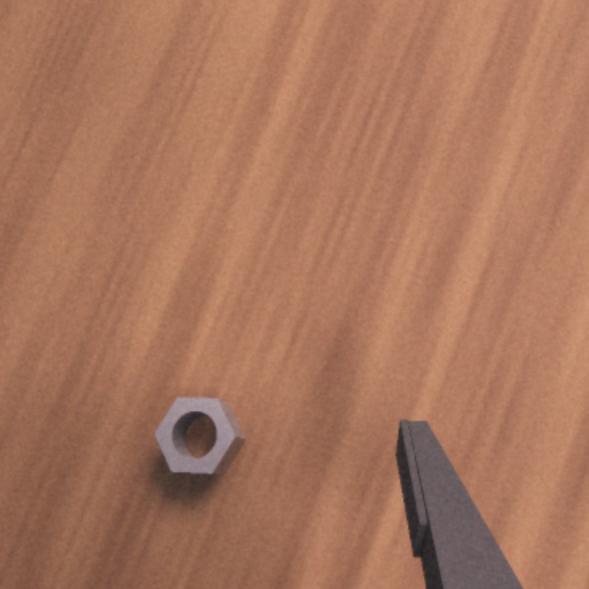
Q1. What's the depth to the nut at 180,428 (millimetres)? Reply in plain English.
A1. The nut at 180,428 has a depth from the camera of 212 mm.

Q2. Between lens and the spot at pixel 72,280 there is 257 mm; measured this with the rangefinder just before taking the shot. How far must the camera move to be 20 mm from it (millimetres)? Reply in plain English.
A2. Going by the figure you gave, it's 237 mm.

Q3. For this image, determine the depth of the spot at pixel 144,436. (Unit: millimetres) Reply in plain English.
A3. The range from the camera to the spot at pixel 144,436 is 238 mm.

